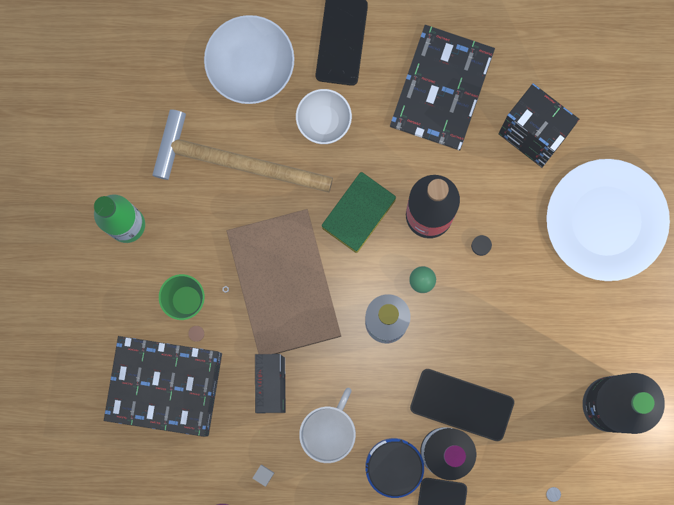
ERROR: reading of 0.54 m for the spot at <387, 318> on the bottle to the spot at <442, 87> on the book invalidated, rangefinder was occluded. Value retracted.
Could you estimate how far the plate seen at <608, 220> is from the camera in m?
2.62 m.
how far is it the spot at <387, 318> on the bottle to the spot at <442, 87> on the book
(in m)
0.44 m.
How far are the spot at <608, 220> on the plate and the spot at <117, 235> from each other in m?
0.78 m.
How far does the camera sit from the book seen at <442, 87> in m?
2.63 m.
